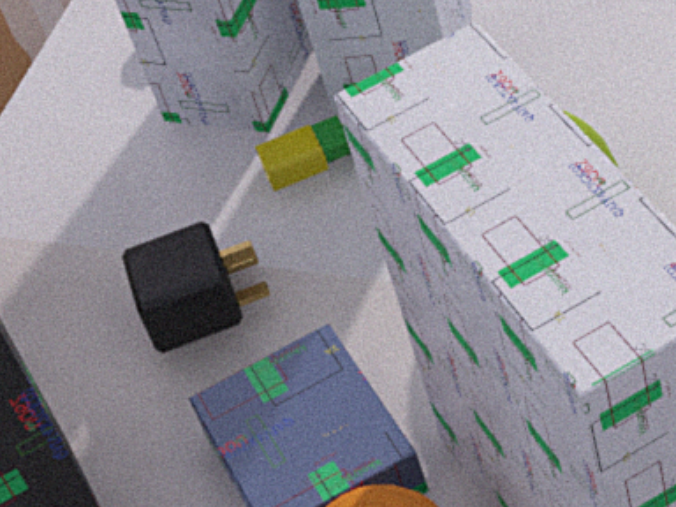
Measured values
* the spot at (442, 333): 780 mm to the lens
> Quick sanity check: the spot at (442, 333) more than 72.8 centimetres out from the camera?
yes
